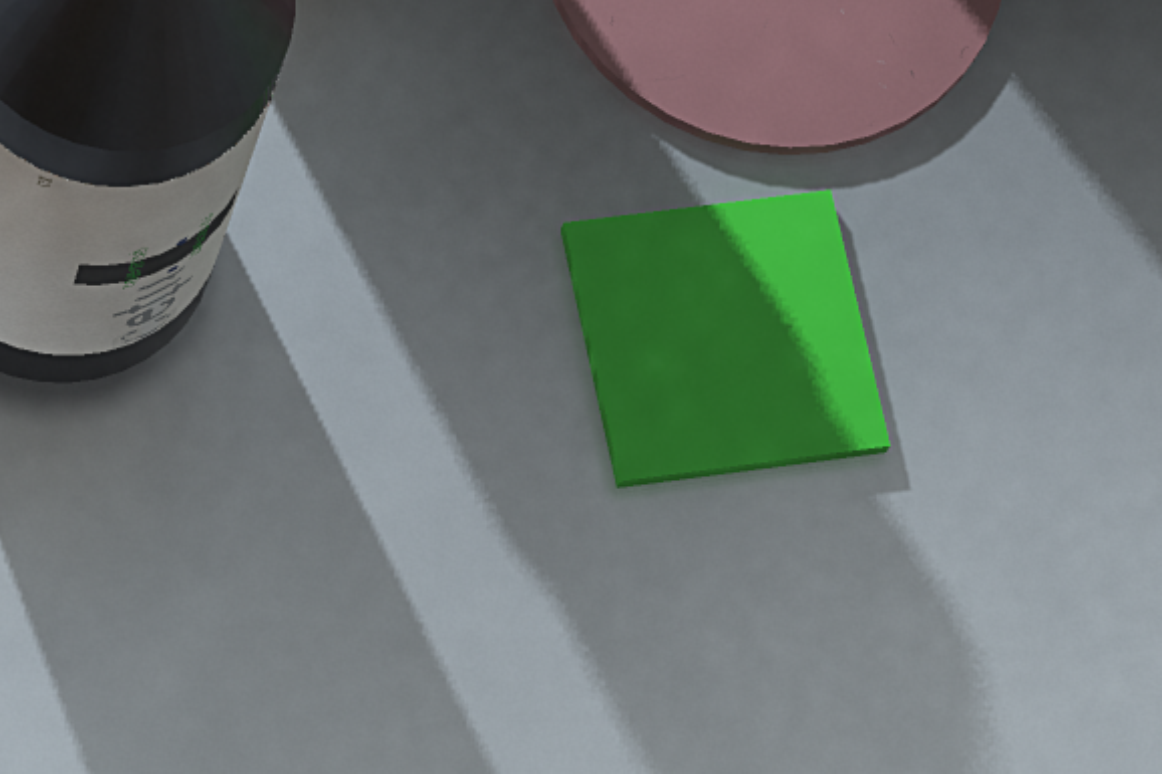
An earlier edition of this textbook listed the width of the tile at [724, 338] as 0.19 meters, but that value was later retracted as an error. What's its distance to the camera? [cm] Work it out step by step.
Real size ≈ 5.7 cm
Edge pixels: (587, 355), (858, 319)
Apparent size = √((858 − 587)² + (355 − 319)²) = 273 px
Focal length ≈ 7360 px
Depth = focal length × real size / apparent size = 7360 × 5.7 / 273 = 153.7 cm
